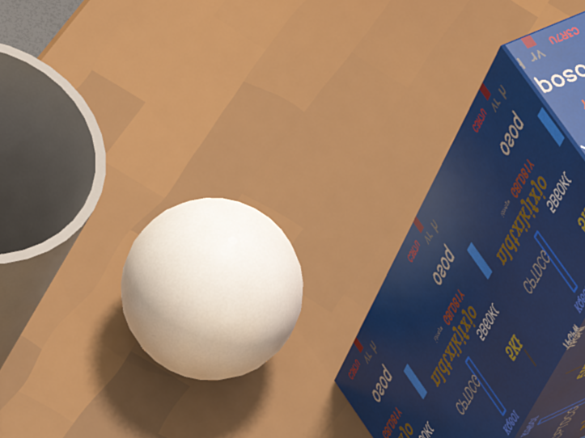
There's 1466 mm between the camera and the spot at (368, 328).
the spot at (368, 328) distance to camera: 1466 mm.
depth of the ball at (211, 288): 1437 mm.
